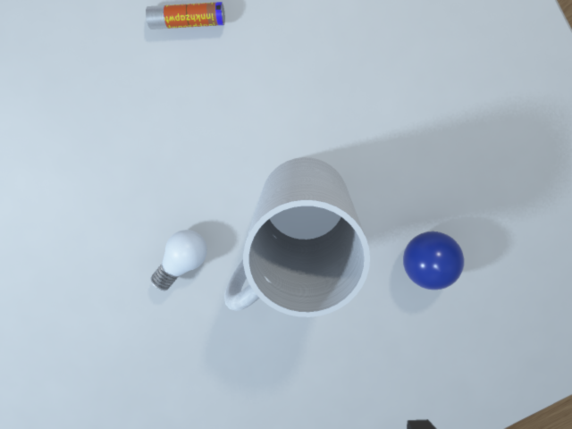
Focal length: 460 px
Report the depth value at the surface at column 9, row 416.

The depth of the surface at column 9, row 416 is 42 cm.

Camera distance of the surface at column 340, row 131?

The distance from the camera to the surface at column 340, row 131 is 33.3 cm.

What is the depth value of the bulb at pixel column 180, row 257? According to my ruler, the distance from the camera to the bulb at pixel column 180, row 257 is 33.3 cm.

The camera sees the bulb at pixel column 180, row 257 at a depth of 33.3 cm.

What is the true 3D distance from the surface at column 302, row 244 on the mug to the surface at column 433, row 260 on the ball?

In the real scene, the surface at column 302, row 244 on the mug and the surface at column 433, row 260 on the ball are separated by 9.4 cm, point to point.

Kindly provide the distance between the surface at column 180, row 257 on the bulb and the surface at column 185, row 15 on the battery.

The segment joining the surface at column 180, row 257 on the bulb and the surface at column 185, row 15 on the battery has a length of 16.4 cm.

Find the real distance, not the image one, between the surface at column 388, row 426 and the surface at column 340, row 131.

The 3D distance between the surface at column 388, row 426 and the surface at column 340, row 131 comes to 26.5 cm.

